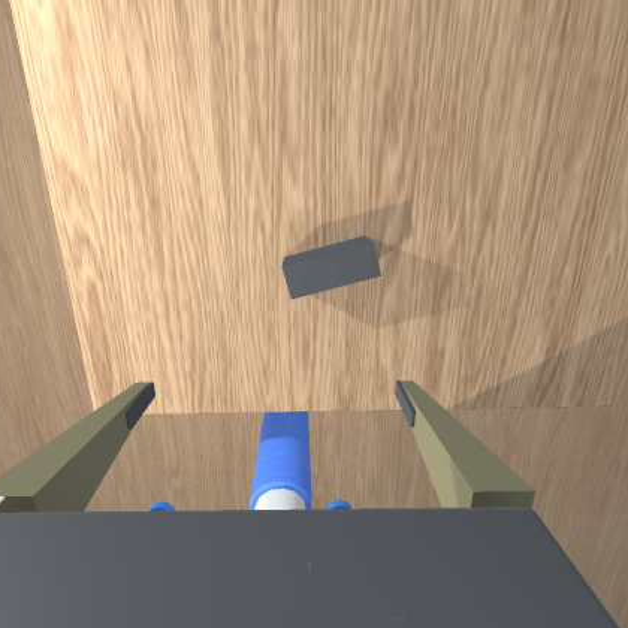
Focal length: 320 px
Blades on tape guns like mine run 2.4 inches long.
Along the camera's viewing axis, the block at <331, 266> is 13 inches out.
